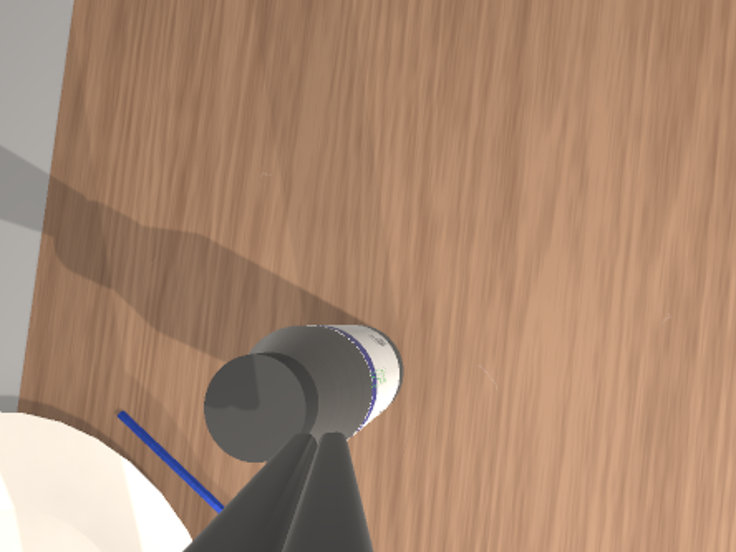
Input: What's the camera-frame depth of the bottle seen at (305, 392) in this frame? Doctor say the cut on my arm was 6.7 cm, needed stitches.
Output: Roughly 17.4 cm.
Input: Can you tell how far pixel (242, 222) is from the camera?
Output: Roughly 32.9 cm.
